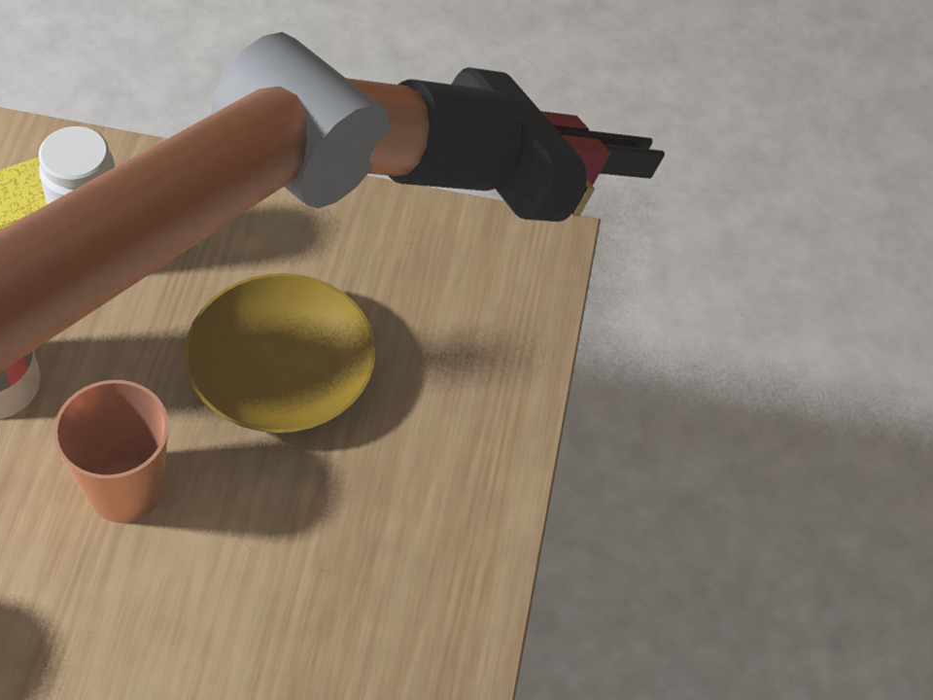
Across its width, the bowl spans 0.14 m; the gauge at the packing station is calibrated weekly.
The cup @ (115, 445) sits 1.13 m from the camera.
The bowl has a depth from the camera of 1.19 m.
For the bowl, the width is 0.14 m.
